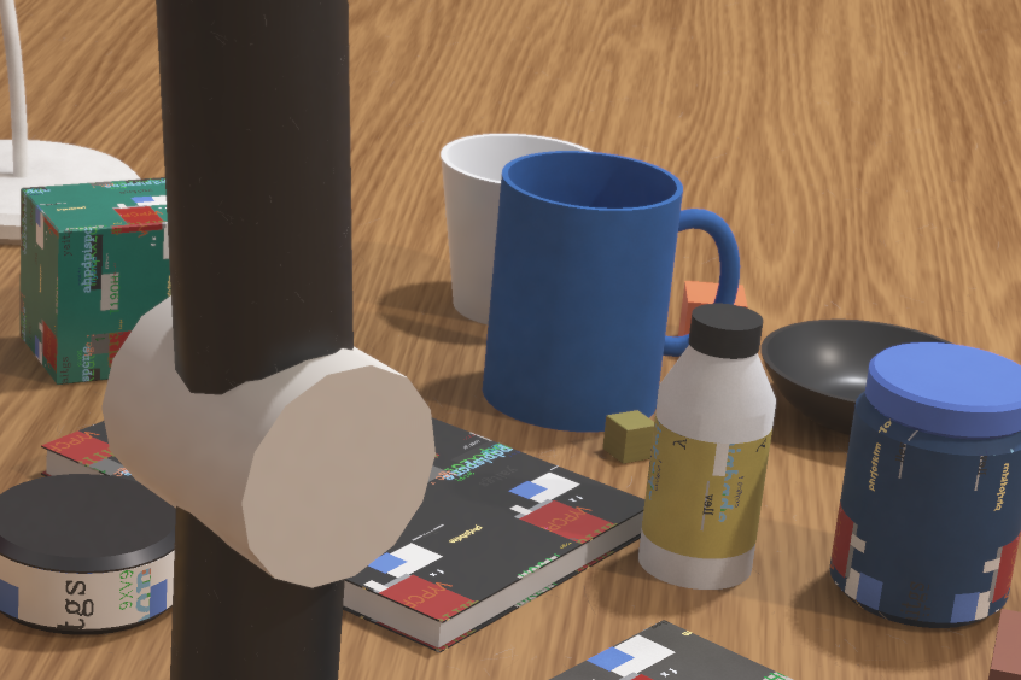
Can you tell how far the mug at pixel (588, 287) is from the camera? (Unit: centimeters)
119.9 centimeters

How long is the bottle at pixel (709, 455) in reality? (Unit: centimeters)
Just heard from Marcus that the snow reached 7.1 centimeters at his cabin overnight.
12.4 centimeters

